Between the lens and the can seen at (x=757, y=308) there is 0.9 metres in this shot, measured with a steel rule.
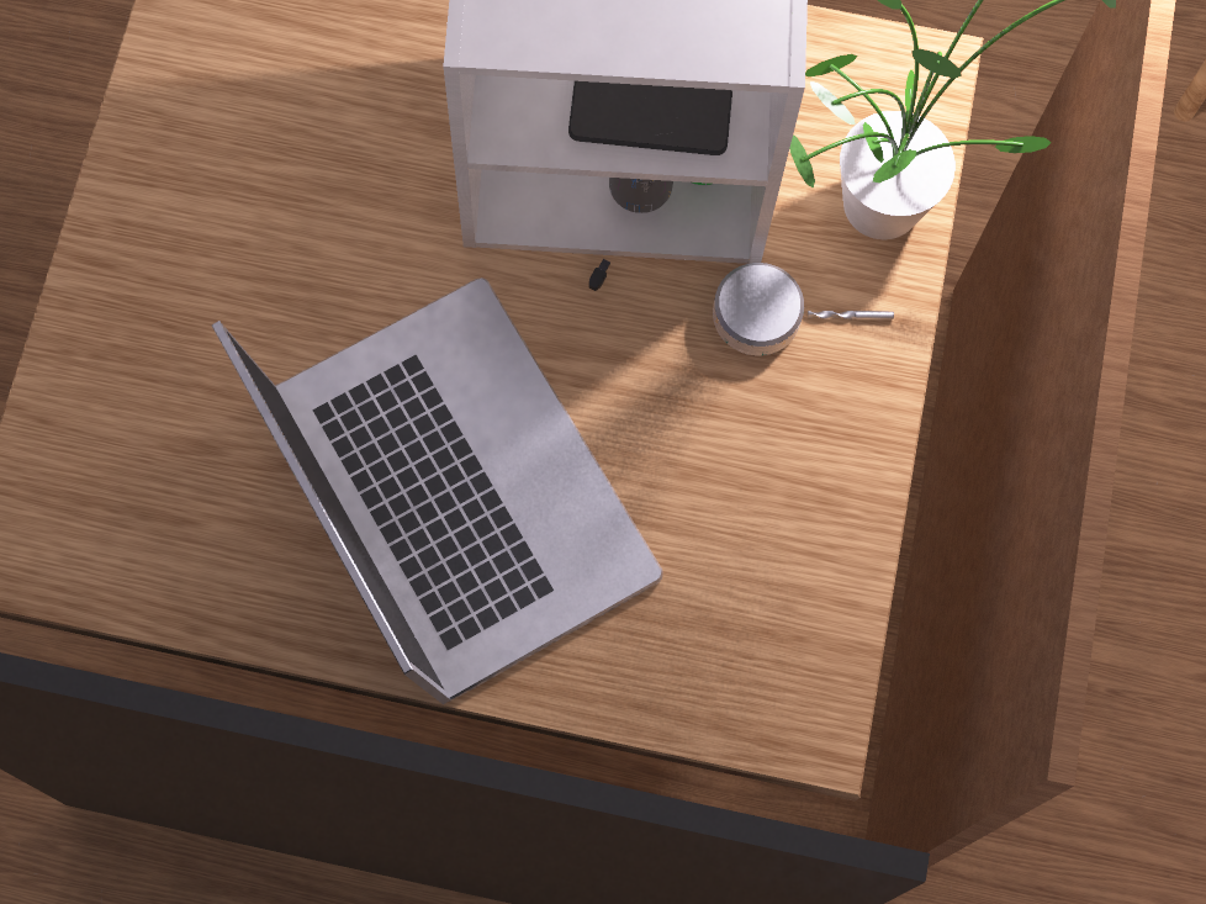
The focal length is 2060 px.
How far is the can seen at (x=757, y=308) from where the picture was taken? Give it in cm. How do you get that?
Depth ≈ 90.0 cm, as given
So the depth is 90.0 cm.
